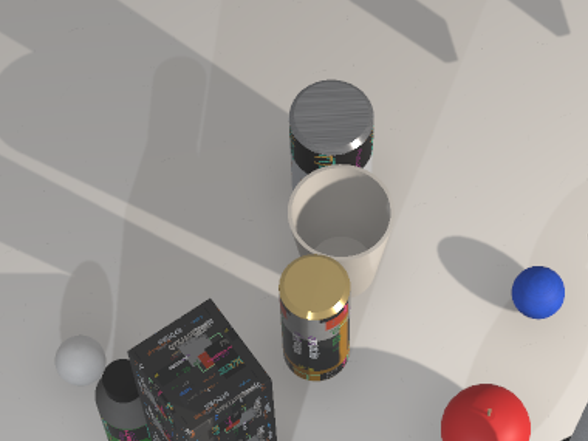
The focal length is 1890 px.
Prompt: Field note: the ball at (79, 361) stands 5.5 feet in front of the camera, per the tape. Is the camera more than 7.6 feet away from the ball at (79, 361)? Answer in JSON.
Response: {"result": false}

